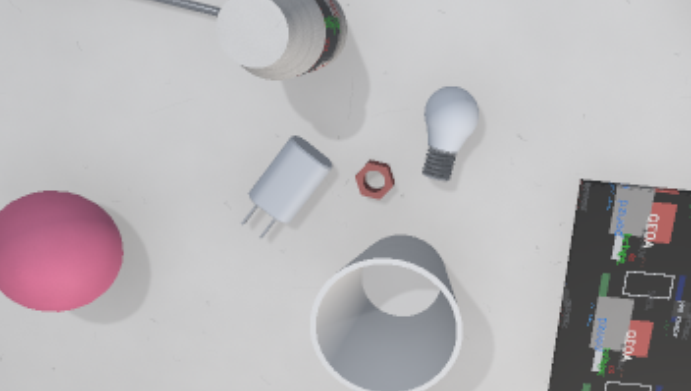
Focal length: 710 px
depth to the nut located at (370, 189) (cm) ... 41
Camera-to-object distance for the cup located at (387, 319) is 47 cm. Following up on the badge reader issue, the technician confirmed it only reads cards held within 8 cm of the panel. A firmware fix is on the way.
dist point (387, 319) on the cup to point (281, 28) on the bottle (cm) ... 21
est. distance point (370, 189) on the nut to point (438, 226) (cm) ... 5
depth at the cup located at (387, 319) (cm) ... 47
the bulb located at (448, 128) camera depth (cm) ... 41
